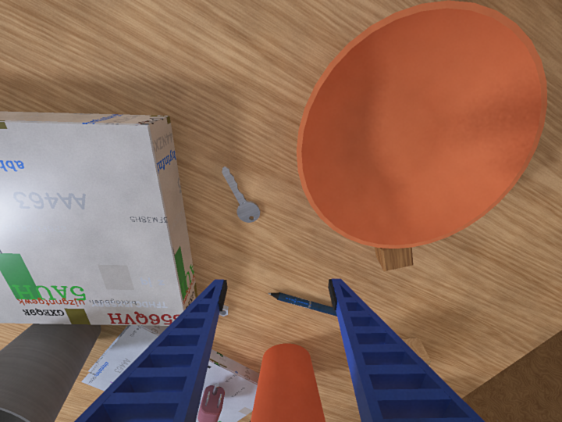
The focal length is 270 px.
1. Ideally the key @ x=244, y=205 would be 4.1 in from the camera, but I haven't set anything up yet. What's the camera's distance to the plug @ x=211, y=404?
About 11.4 in
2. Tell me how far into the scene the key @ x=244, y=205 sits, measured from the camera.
About 8.4 in
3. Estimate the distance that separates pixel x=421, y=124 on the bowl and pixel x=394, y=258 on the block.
About 3.9 in
